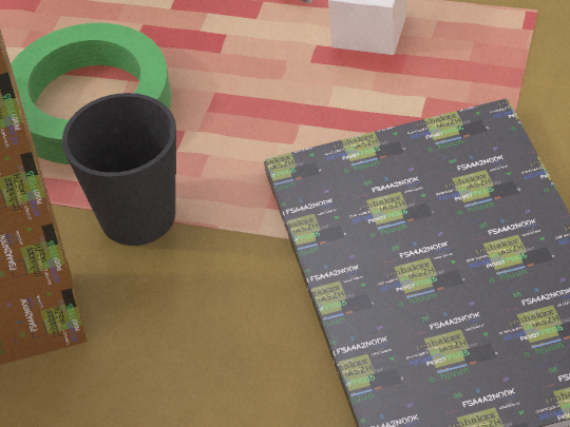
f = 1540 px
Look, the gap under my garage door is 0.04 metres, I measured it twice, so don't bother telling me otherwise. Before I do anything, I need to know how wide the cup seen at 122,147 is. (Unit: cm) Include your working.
Distance ≈ 90.9 cm
Endpoints: (73, 169), (175, 169)
Span in pixels = 175 - 73 = 102 px
Actual span = distance · span in pixels / focal length = 90.9 · 102 / 1540 = 6.0 cm
